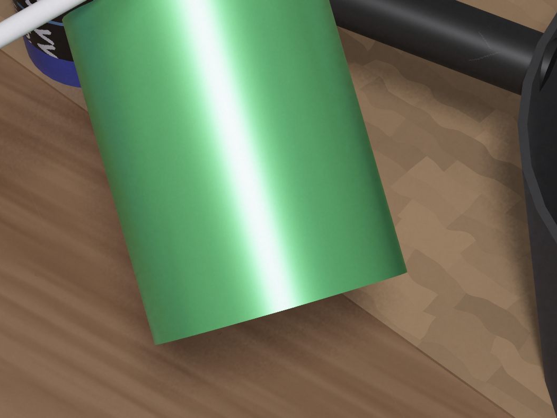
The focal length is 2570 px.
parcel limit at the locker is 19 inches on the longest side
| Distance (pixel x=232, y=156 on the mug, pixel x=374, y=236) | 2 inches |
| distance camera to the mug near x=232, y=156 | 26 inches |
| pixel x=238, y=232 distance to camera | 26 inches |
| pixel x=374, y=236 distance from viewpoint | 27 inches |
